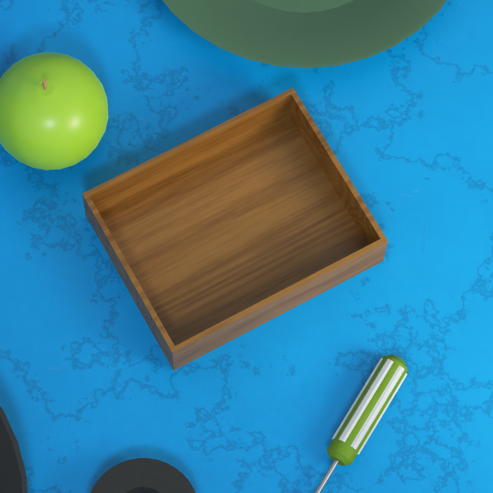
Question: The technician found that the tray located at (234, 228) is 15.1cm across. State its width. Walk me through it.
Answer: True span = 15.1 cm (from the question)
No estimate is needed, so the answer is 15.1 cm.
